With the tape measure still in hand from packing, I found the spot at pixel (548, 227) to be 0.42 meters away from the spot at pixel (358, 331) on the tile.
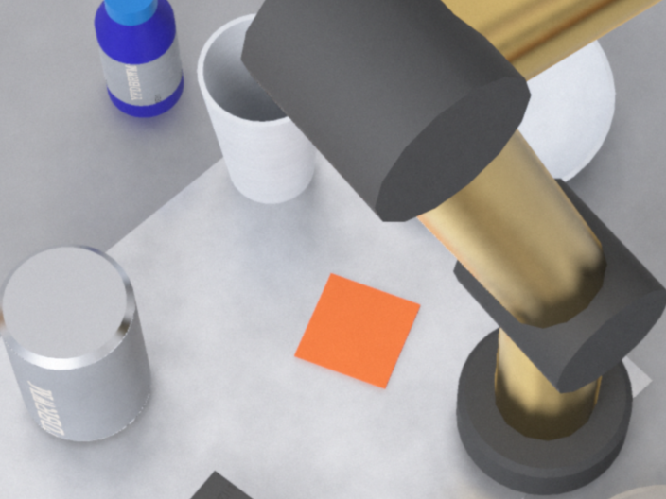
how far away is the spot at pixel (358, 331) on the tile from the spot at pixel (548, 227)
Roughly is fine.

0.42 meters

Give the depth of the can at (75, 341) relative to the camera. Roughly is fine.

about 1.56 meters

